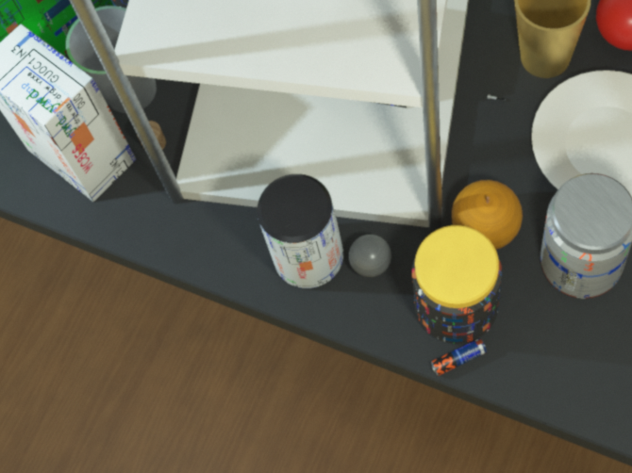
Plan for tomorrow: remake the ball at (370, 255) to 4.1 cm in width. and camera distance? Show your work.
Real span ~ 3.8 cm
Edges: (349, 255), (390, 255)
Span in the image = 390 - 349 = 41 px
Focal length ~ 1240 px
Depth = focal length * real span / span in the image = 1240 * 3.8 / 41 = 114.9 cm
